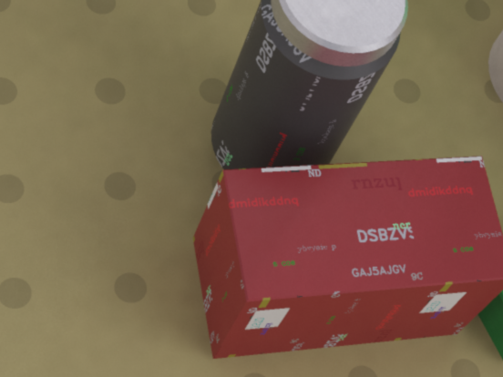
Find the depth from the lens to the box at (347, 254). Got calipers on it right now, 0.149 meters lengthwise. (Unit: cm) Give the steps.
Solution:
True span ≈ 14.9 cm (from the question)
Edge pixels: (197, 266), (502, 235)
Span in the image = √((502 - 197)² + (266 - 235)²) = 307 px
Focal length ≈ 1300 px
Distance from the camera = focal length × true span / span in the image = 1300 × 14.9 / 307 = 63.1 cm
